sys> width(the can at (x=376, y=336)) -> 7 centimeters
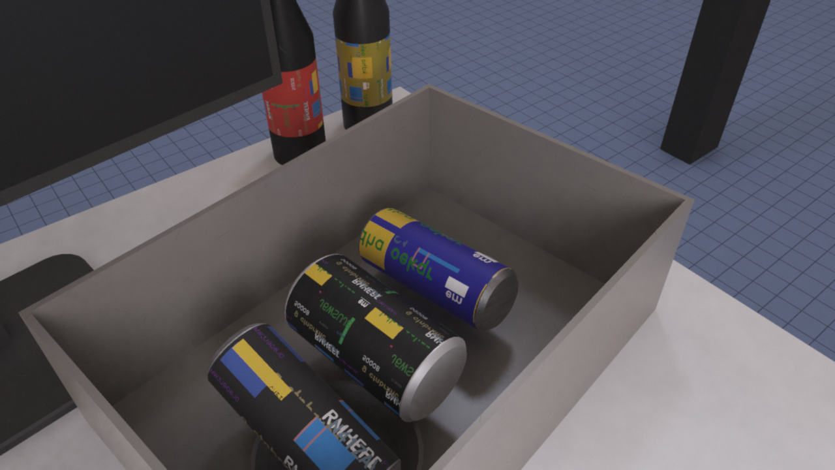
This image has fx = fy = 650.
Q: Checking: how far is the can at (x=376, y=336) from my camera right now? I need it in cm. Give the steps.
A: True size = 7.0 cm (given)
Endpoints: (344, 371), (403, 298)
Size in pixels = √((403 − 344)² + (371 − 298)²) = 94 px
Depth = focal length × true size / size in pixels = 650 × 7.0 / 94 = 48.4 cm
